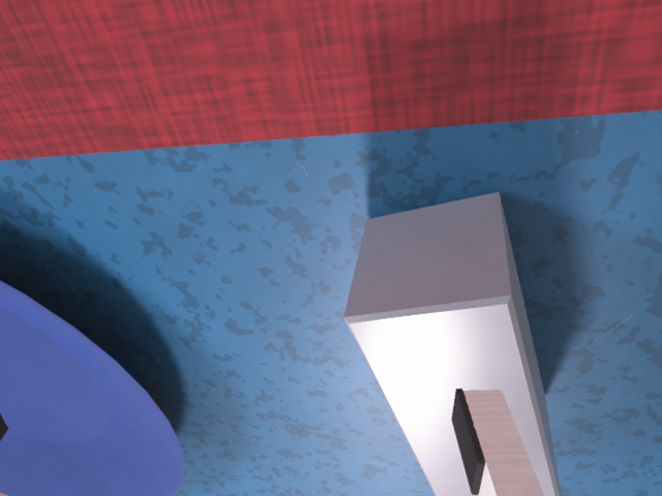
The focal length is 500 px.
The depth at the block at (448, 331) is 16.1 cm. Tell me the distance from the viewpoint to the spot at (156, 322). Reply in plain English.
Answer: Depth: 29.1 cm.
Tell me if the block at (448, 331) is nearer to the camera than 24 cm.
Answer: Yes.
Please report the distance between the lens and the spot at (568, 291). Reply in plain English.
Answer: The depth is 21.8 cm.
